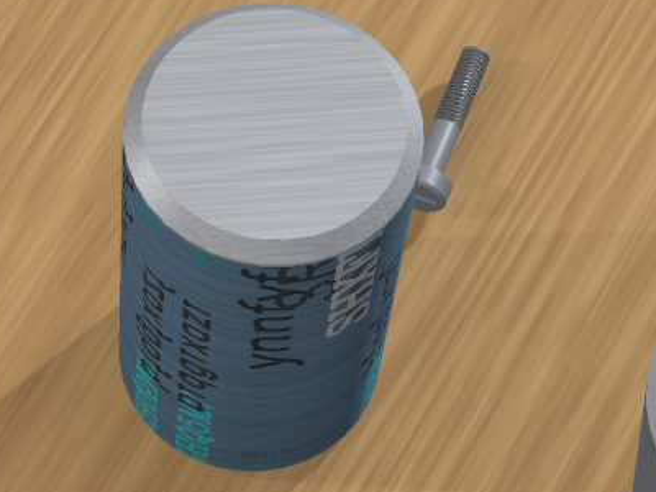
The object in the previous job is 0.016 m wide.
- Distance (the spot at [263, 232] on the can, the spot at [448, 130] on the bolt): 0.152 m
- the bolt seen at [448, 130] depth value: 0.785 m
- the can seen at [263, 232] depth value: 0.643 m
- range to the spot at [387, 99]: 0.66 m
